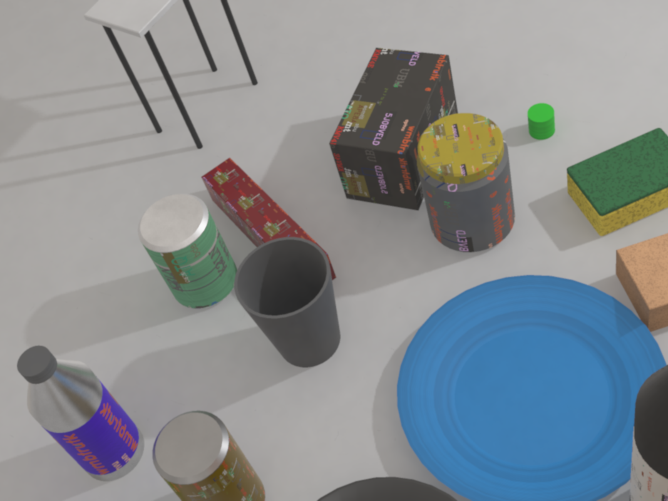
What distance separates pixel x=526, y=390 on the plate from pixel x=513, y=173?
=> About 26.7 centimeters.
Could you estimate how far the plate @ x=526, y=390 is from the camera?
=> About 90.5 centimeters.
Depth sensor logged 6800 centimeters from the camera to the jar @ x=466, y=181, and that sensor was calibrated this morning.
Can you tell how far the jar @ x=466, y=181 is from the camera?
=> 6800 centimeters can't be right. It looks like about 92.7 centimeters.
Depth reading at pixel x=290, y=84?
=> About 122.7 centimeters.
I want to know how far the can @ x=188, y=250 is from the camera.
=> About 96.7 centimeters.
